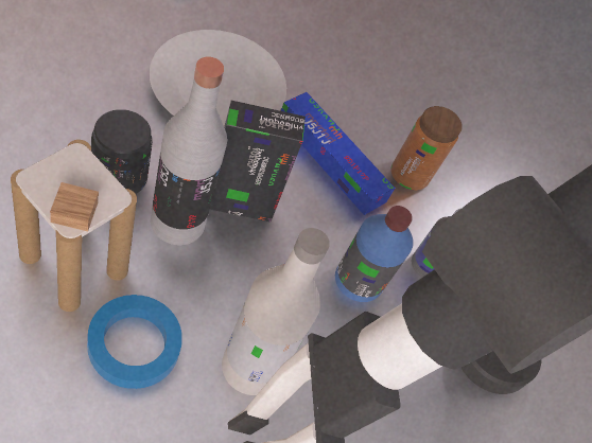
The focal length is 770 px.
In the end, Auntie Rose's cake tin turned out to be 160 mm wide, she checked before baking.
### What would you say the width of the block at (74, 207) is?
Approximately 44 mm.

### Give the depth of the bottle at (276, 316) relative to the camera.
786 mm.

